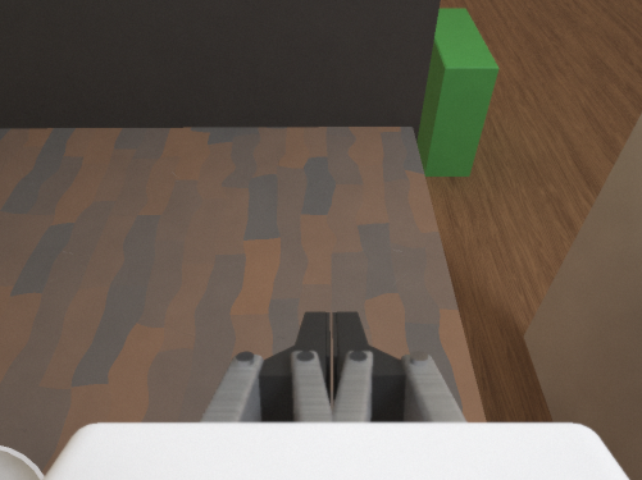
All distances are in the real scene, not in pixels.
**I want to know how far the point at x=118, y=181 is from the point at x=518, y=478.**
Around 675 millimetres, point to point.

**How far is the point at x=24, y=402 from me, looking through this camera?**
It's 442 millimetres away.

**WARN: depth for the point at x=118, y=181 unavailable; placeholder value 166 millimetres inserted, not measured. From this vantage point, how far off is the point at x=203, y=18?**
The camera is 635 millimetres from the point at x=203, y=18.

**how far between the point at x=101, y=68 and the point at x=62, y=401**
456 millimetres

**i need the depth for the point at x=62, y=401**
It's about 443 millimetres away.

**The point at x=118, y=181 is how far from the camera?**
Its depth is about 661 millimetres.

